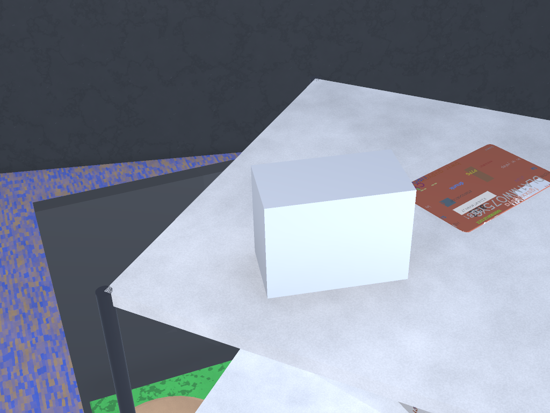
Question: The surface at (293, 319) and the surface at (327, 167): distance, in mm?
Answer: Roughly 74 mm

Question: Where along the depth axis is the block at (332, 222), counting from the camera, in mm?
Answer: Roughly 349 mm

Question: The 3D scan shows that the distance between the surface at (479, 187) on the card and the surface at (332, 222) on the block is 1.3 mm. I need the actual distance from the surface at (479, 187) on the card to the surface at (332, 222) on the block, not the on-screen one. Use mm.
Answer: I think there's been a mix-up: it looks like 133 mm, not 1.3 mm.

